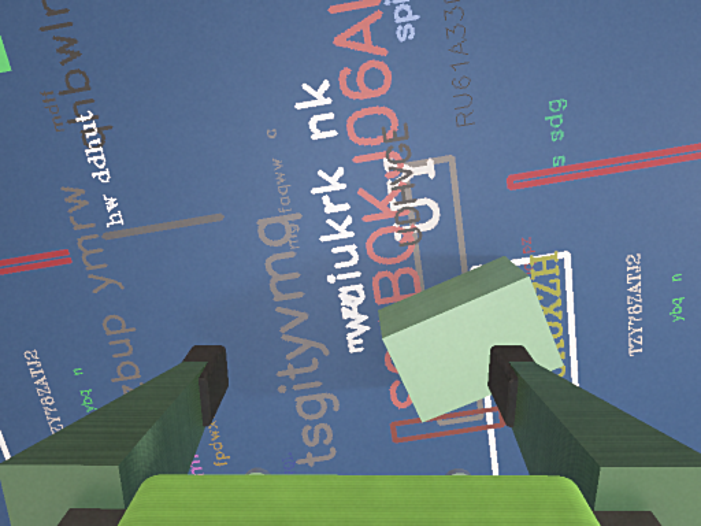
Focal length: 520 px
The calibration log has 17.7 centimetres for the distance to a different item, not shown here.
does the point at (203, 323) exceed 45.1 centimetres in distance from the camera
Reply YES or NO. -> NO
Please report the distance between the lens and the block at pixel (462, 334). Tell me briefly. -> Estimated at 25 centimetres.
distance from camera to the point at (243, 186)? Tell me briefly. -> About 27.1 centimetres.
